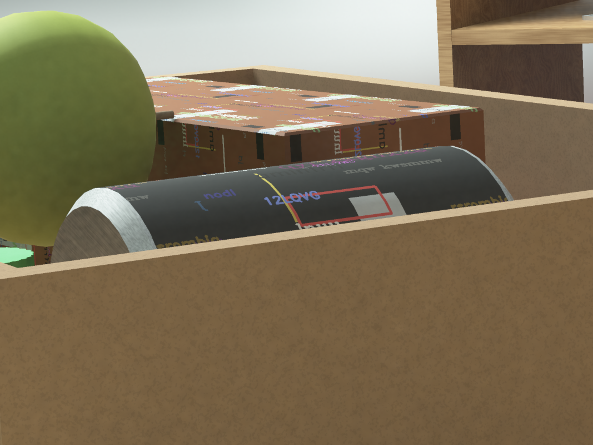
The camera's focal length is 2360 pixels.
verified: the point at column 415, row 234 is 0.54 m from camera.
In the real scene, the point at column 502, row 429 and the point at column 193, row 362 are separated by 0.08 m, point to point.
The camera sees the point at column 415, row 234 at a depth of 0.54 m.
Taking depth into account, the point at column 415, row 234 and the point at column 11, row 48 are 0.2 m apart.
